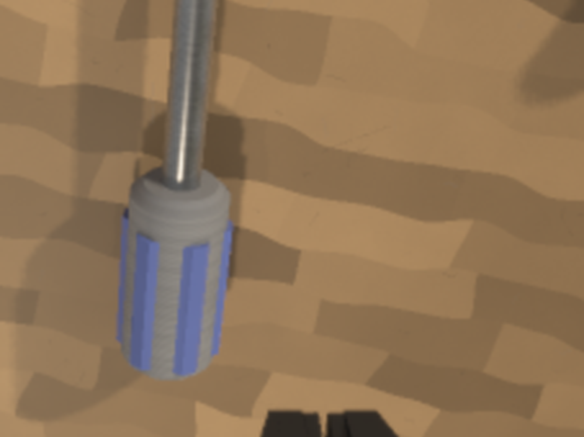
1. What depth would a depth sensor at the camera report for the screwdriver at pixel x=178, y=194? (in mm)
225 mm or so.
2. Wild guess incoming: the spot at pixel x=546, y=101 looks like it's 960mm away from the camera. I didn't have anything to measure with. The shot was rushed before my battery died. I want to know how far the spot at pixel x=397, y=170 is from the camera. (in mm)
248 mm from the camera.
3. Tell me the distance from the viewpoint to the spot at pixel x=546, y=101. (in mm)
243 mm, roughly.
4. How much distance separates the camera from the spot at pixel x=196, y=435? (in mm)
That's 287 mm.
